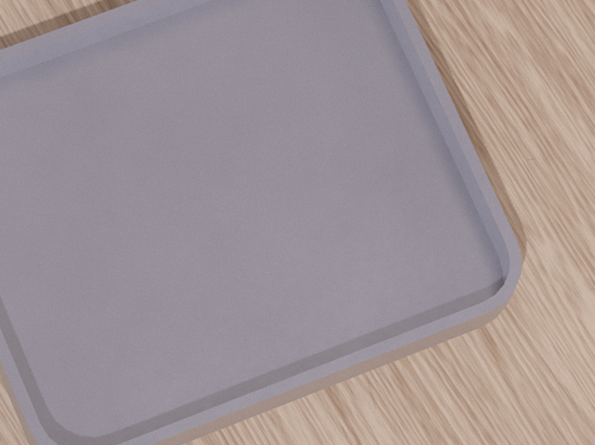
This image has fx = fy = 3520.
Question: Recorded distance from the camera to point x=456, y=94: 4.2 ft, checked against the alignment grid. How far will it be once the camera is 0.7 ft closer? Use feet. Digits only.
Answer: 3.5

